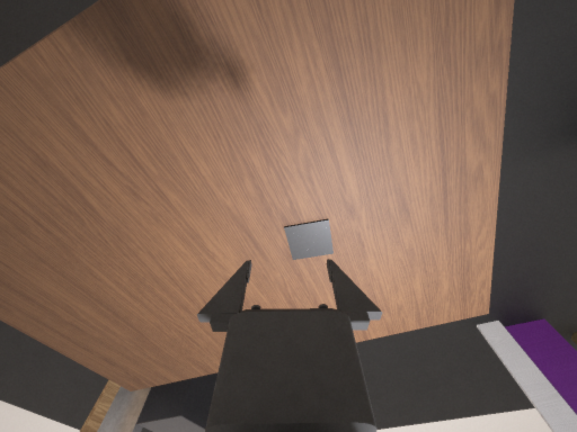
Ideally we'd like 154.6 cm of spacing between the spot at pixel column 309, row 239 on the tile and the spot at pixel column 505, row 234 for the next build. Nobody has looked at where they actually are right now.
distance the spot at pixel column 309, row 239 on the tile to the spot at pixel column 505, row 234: 176.3 cm
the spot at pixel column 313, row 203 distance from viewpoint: 35.3 cm
